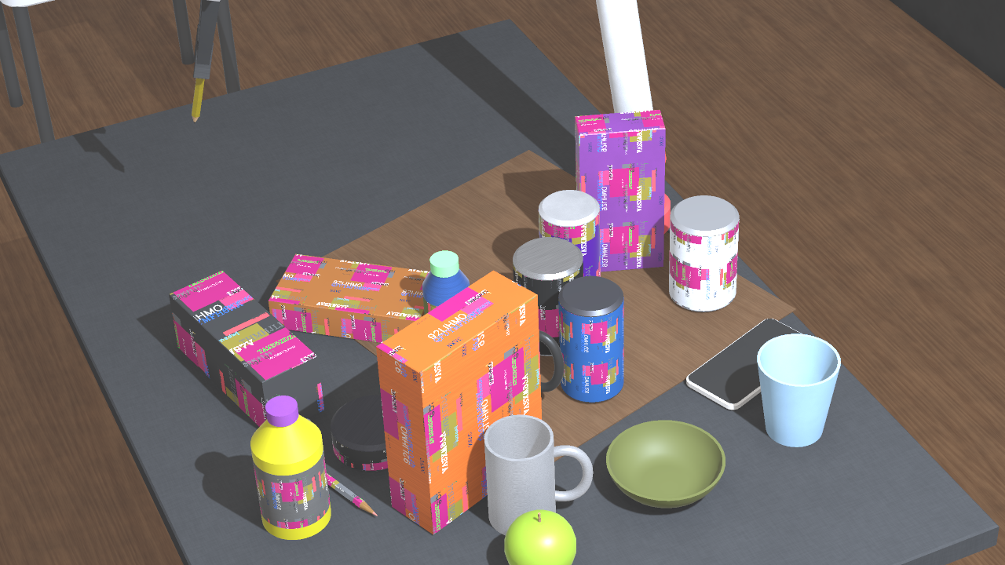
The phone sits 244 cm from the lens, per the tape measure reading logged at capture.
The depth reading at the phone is 244 cm.
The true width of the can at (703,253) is 8 cm.
